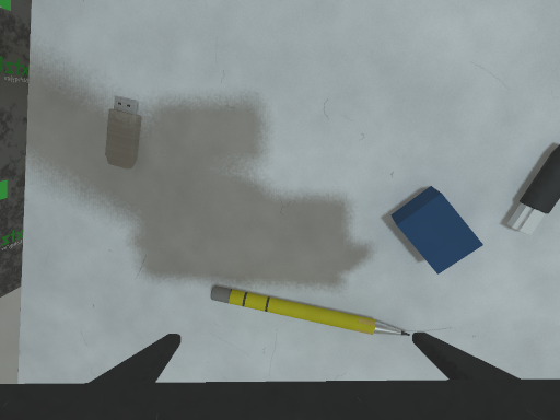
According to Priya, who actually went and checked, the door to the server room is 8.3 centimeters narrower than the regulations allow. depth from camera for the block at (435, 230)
19.7 centimeters
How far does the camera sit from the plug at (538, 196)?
19.3 centimeters
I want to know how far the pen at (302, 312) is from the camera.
23.7 centimeters
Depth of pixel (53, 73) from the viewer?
23 centimeters
